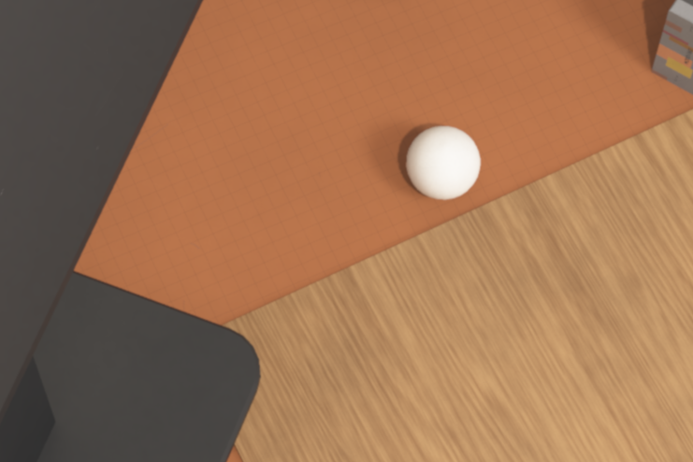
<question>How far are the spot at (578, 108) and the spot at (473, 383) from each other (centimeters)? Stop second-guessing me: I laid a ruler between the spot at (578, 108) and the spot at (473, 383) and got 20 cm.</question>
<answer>20</answer>
